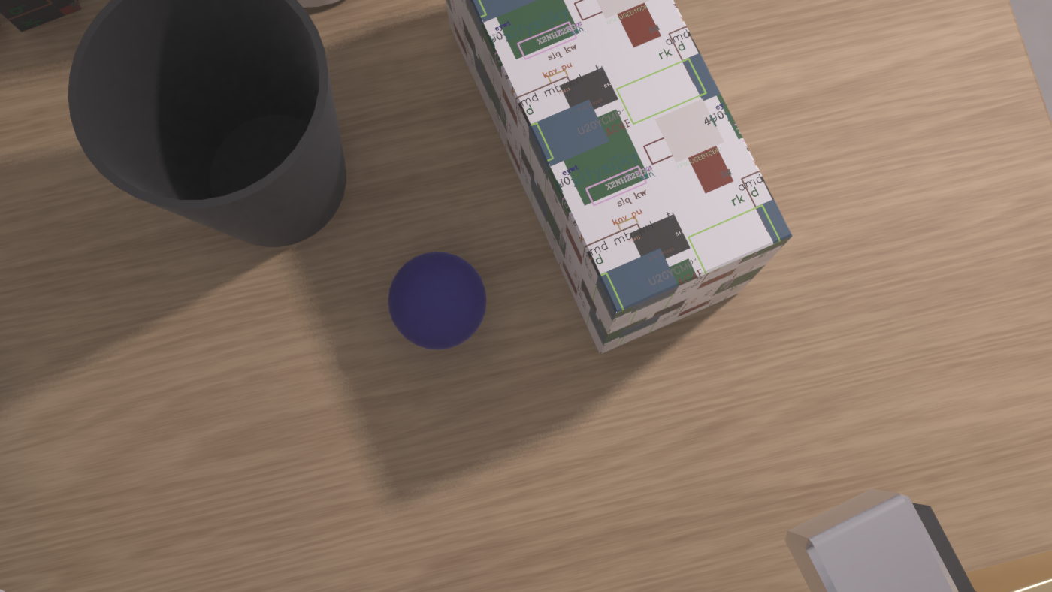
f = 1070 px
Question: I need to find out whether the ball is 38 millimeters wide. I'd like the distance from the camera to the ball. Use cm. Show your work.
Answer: Physical size ≈ 3.9 cm
Opposite edges: (402, 335), (472, 266)
Size in pixels = √((472 - 402)² + (335 - 266)²) = 98 px
Depth = focal length × physical size / size in pixels = 1070 × 3.9 / 98 = 42.6 cm
